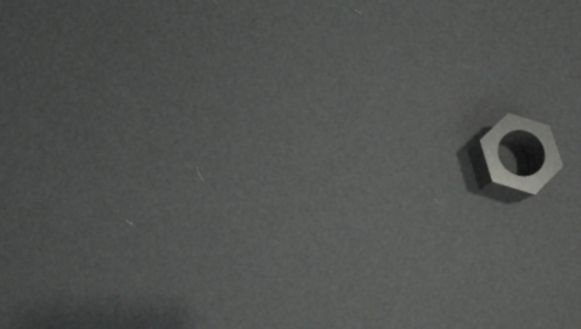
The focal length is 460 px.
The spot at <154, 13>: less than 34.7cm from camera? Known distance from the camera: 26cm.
yep
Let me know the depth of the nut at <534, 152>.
approx. 21.5cm
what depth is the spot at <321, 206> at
approx. 22.5cm
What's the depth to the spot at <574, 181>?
approx. 21.9cm
